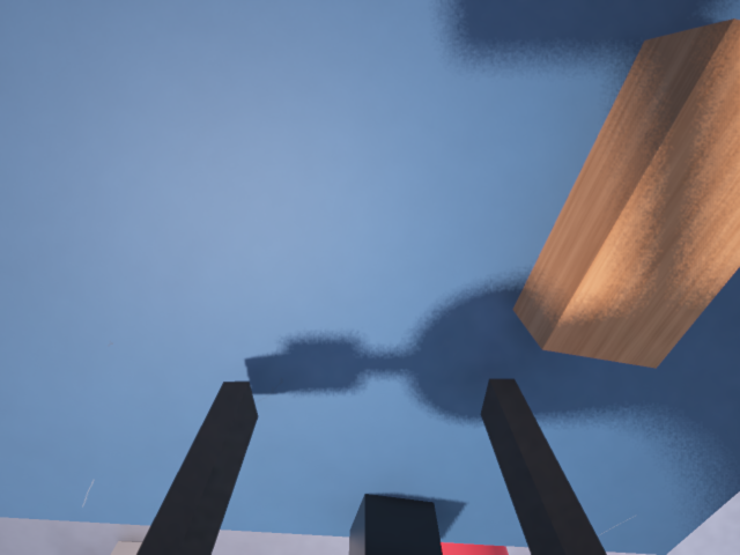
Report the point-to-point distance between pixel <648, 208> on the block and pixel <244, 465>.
approx. 20.2 cm
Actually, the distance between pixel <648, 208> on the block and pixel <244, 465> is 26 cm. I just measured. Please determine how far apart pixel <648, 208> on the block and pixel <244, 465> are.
26 cm
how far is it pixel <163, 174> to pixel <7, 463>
approx. 24.6 cm
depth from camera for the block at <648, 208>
approx. 10.8 cm
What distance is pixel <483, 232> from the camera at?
approx. 14.4 cm
